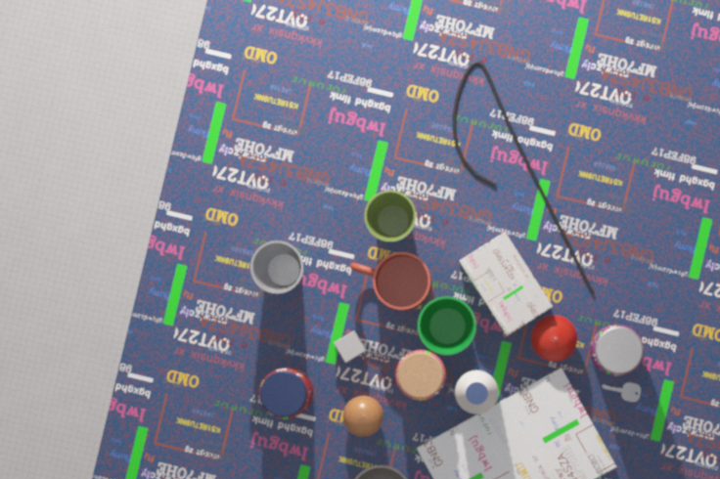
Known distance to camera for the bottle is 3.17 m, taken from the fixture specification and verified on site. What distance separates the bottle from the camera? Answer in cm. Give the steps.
Depth = 317.0 cm (from the question)
No estimate is needed, so the answer is 317.0 cm.
